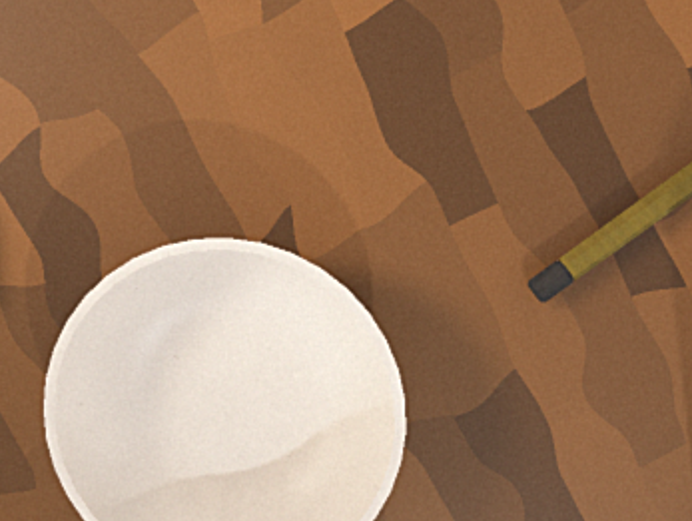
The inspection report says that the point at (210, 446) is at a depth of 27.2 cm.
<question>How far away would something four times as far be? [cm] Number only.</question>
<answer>108.8</answer>
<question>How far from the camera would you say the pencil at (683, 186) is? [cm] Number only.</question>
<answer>25.4</answer>
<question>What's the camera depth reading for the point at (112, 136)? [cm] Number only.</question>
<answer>26.5</answer>
